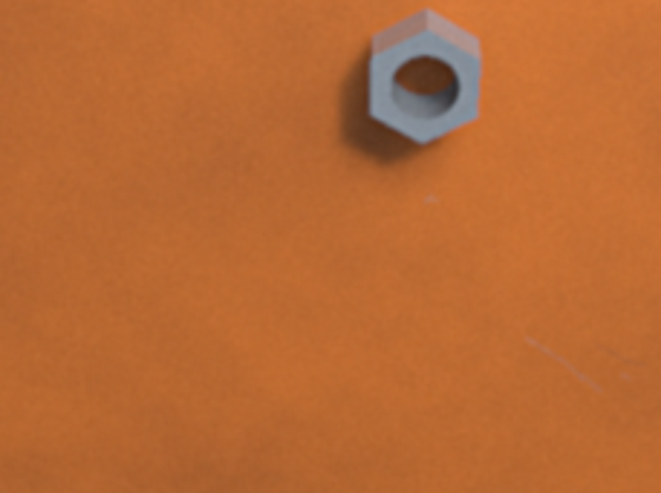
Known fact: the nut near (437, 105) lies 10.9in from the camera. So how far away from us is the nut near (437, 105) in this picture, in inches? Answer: 10.9
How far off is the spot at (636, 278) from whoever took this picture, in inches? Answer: 12.1
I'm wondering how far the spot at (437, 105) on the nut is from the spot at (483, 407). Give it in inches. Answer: 3.8
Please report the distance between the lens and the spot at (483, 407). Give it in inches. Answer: 13.1
